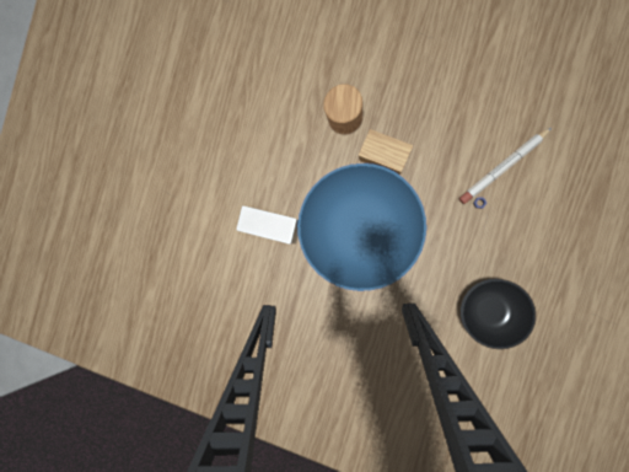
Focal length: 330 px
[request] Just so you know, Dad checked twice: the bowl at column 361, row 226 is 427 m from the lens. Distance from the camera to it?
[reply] I think there's been a mix-up: it looks like 427 mm, not 427 m.
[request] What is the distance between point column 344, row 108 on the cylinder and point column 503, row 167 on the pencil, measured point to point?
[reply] 202 mm.
